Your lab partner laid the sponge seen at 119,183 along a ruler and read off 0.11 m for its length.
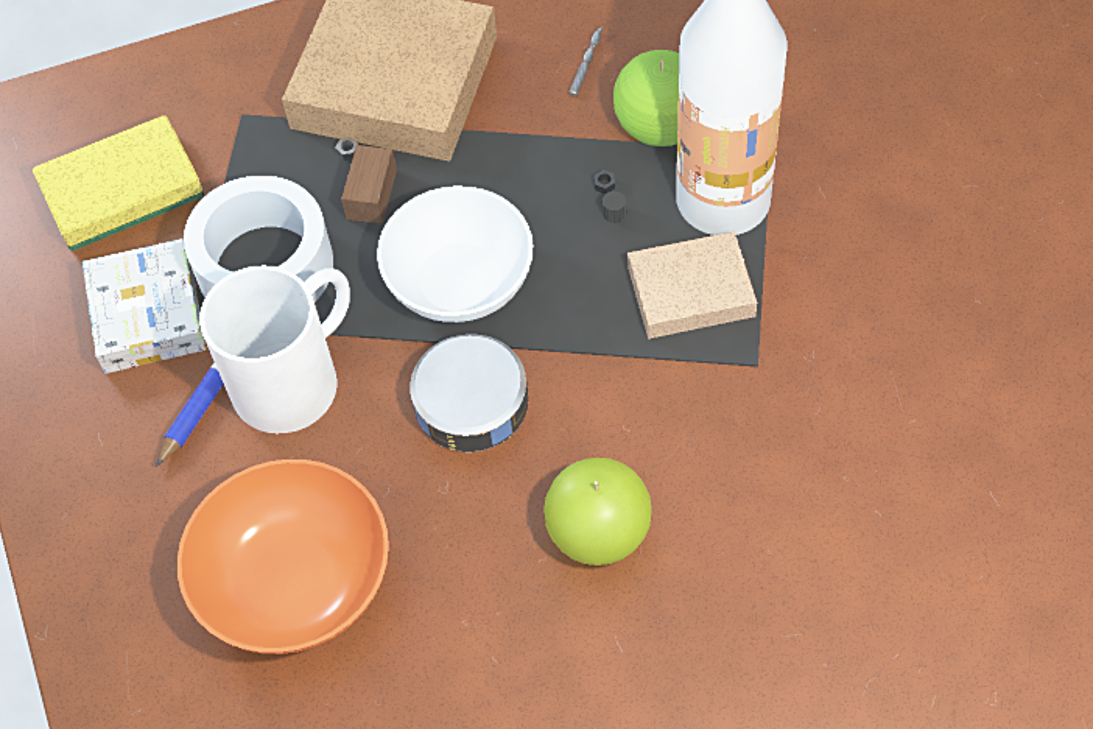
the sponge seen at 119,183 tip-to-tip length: 0.11 m
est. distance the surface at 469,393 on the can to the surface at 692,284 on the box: 0.19 m
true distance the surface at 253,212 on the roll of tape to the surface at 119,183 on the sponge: 0.11 m
